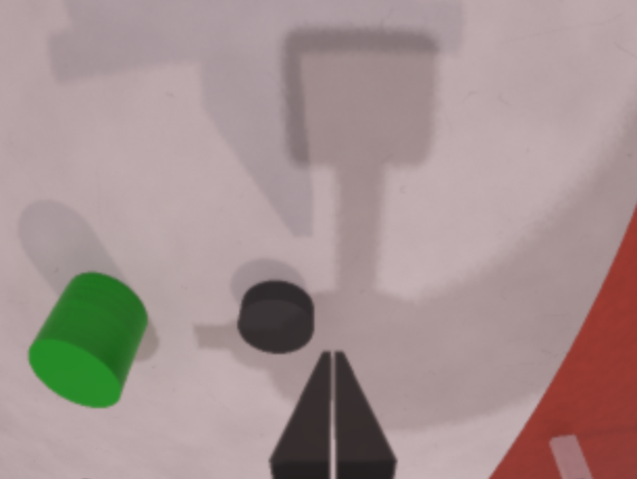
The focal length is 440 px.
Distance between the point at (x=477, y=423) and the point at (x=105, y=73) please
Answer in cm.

24cm.

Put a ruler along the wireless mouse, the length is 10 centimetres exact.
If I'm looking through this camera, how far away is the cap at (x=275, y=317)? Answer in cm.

15.5cm.

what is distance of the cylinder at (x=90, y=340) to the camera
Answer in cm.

13.3cm.

